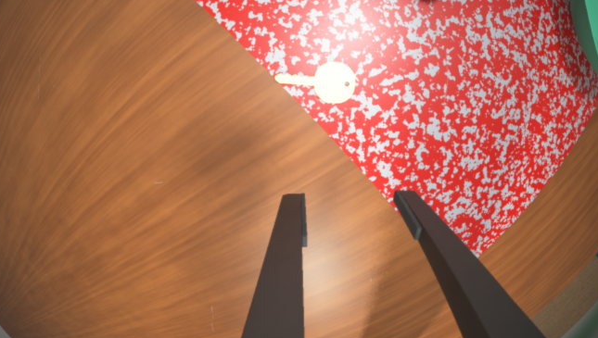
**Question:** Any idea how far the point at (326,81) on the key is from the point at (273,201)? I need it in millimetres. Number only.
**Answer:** 94

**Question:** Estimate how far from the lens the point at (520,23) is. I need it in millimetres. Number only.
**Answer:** 147

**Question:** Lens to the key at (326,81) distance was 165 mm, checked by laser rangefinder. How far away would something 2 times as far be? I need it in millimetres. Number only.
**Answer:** 330

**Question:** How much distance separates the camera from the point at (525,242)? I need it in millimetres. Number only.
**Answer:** 217

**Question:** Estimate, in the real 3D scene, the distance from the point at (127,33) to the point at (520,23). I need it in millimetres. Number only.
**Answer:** 322

